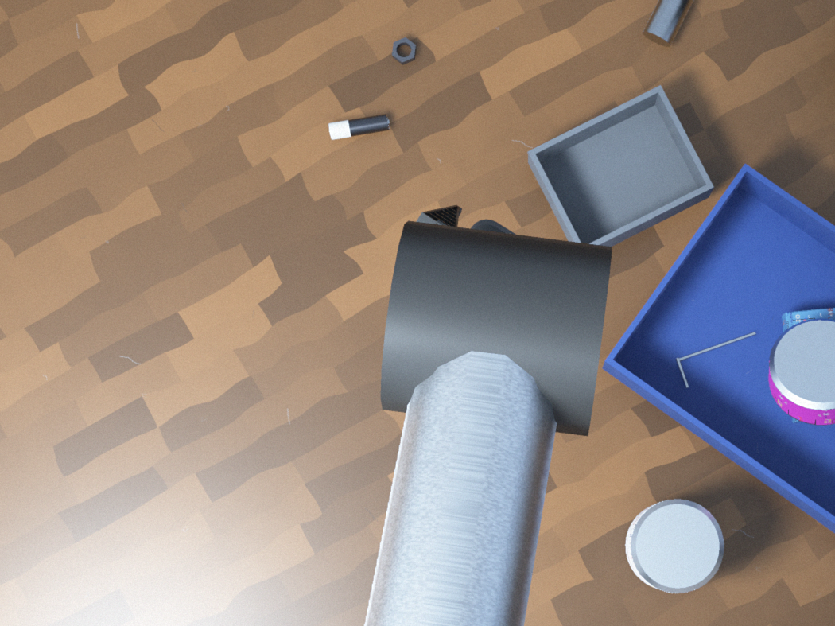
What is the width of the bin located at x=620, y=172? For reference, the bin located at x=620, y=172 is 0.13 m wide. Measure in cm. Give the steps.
Physical span = 13.0 cm (from the question)
Answer: 13.0 cm
